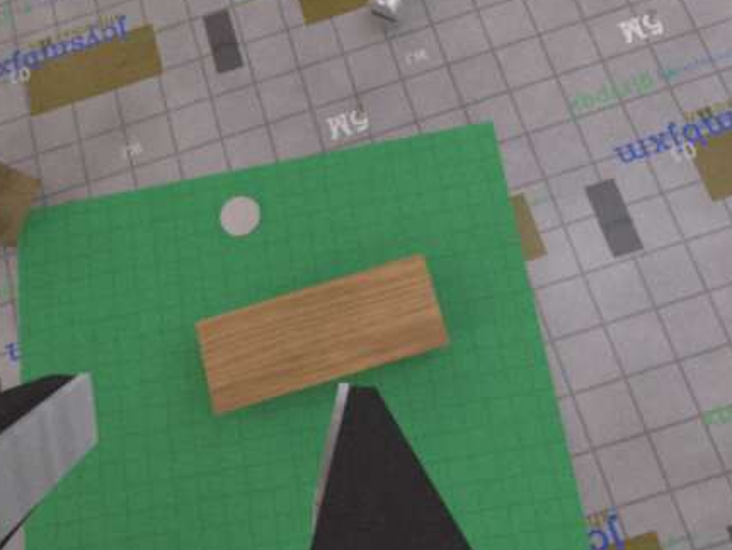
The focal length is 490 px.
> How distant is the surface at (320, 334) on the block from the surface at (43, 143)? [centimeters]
21.9 centimeters
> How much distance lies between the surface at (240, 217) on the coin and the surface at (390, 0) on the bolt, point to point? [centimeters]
14.7 centimeters
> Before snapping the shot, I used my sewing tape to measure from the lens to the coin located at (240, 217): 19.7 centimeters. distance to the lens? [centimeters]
19.7 centimeters
